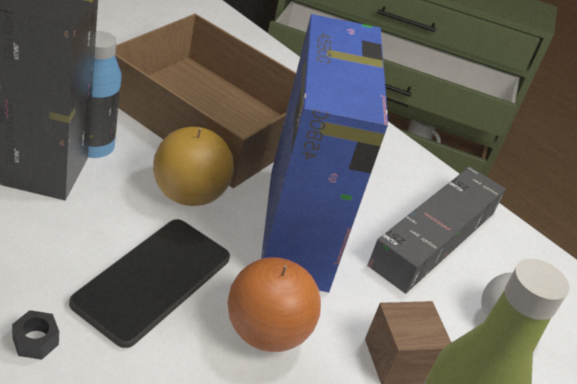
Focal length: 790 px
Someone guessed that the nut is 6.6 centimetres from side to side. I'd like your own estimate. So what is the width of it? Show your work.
Distance ≈ 60.7 cm
Edges: (12, 334), (58, 334)
Apparent span = 58 - 12 = 46 px
True span = distance × apparent span / focal length = 60.7 × 46 / 790 = 3.5 cm
